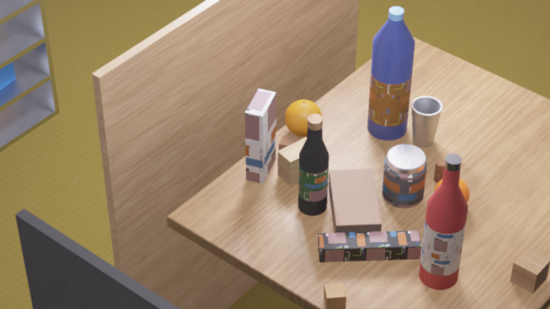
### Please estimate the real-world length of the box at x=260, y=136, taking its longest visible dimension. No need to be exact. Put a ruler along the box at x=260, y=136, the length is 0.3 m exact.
0.3 m.

